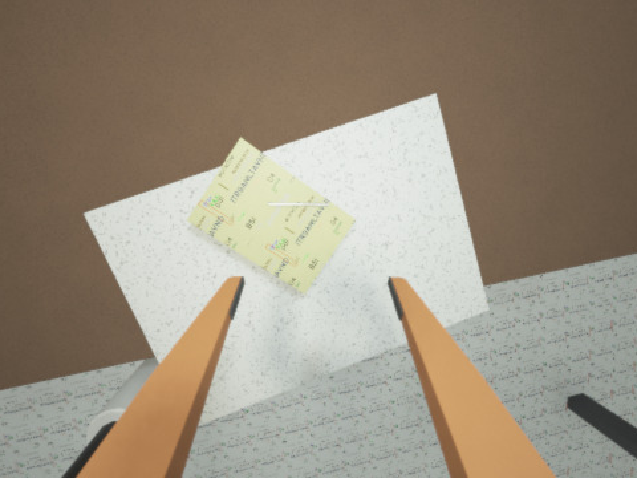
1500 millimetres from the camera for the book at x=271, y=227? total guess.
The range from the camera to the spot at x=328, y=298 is 401 millimetres.
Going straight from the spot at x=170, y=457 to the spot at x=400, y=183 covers 385 millimetres.
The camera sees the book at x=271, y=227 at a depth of 340 millimetres.
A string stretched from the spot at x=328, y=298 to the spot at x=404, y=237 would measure 154 millimetres.
